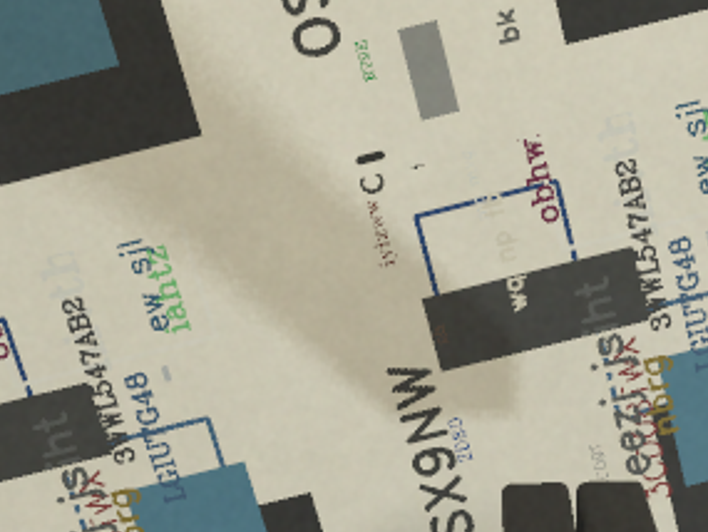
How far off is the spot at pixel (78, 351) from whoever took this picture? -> 0.15 m.
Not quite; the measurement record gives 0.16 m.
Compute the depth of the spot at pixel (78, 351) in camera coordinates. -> 0.16 m.
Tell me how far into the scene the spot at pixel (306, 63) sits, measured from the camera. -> 0.15 m.
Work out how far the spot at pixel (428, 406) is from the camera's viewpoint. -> 0.16 m.
